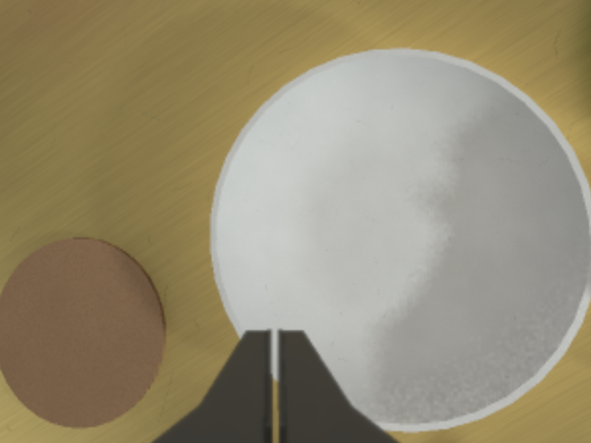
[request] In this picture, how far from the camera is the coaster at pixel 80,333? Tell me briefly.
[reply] 0.336 metres from the camera.
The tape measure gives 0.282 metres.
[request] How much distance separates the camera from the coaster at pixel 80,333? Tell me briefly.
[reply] The answer is 0.282 metres.
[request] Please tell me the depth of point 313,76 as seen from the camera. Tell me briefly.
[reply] Depth: 0.242 metres.
